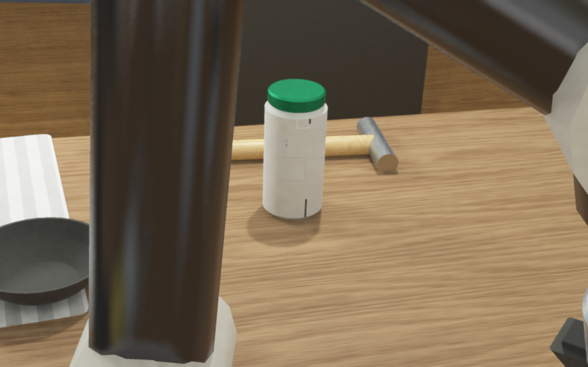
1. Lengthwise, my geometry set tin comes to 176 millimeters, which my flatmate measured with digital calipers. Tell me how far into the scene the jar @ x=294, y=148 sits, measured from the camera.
940 millimeters
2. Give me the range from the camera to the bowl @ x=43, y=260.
888 millimeters
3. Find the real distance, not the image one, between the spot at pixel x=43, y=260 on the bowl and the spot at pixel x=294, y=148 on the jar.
277 millimeters
